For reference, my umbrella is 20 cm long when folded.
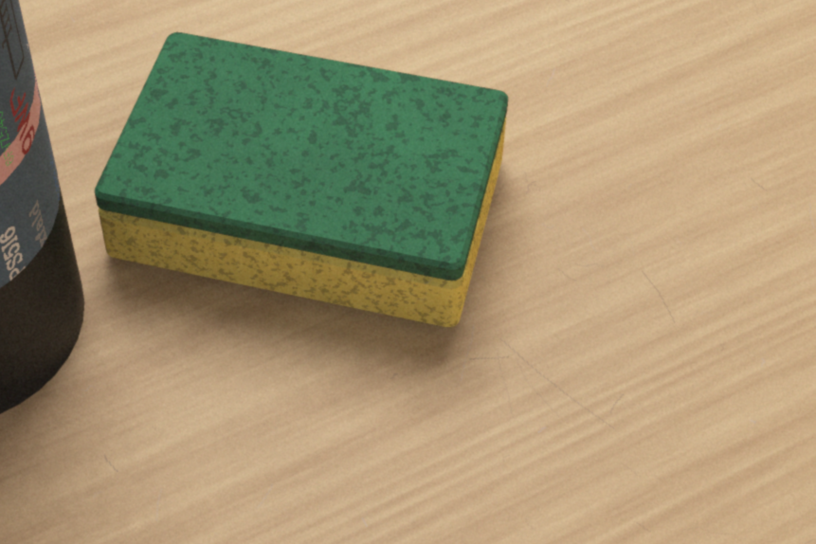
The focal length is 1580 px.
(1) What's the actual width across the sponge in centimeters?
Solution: 6
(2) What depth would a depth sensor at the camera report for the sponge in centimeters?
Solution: 36
